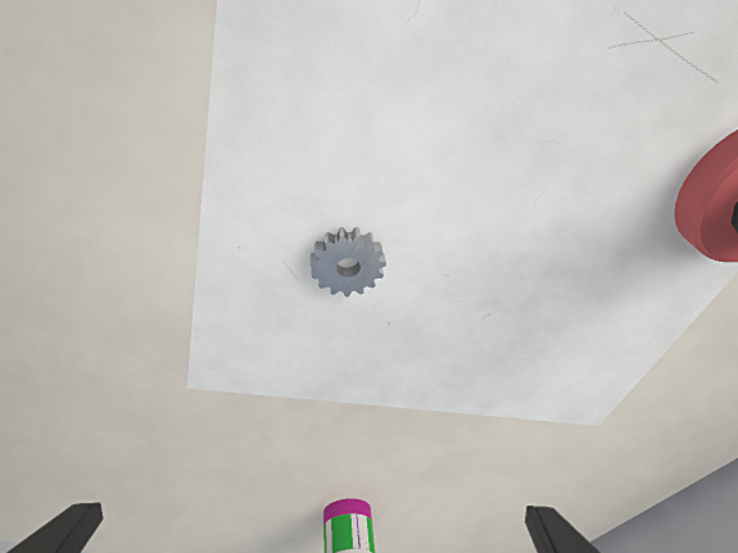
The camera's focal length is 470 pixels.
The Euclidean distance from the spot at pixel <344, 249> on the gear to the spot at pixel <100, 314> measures 16.1 centimeters.
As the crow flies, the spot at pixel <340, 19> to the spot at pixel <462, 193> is 11.1 centimeters.
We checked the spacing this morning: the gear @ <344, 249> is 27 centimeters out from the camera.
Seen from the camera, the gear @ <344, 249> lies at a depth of 27 centimeters.
